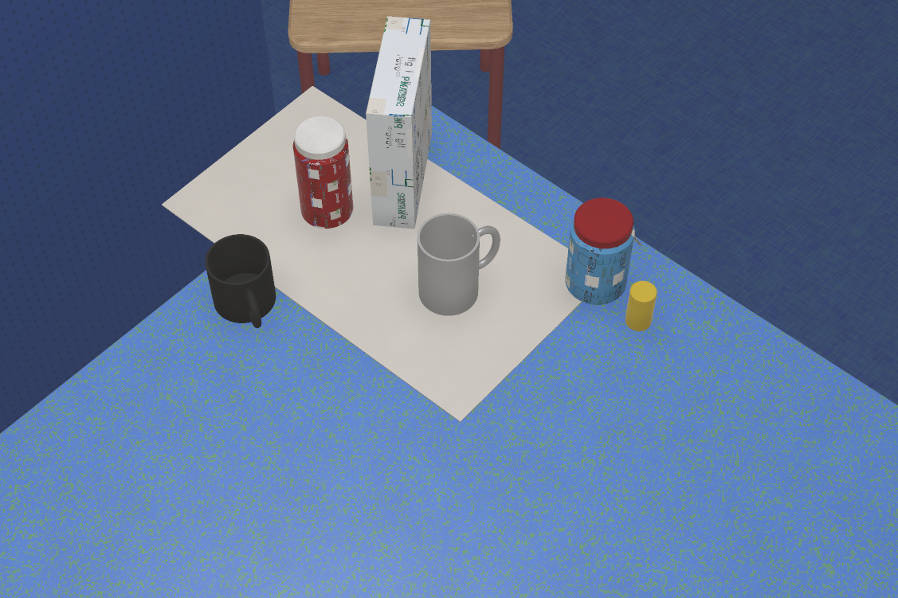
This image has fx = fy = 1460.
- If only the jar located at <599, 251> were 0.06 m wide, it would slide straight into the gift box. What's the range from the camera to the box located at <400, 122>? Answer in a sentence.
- Seen from the camera, the box located at <400, 122> lies at a depth of 1.77 m.
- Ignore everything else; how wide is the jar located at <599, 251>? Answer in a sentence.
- The jar located at <599, 251> measures 0.08 m across.
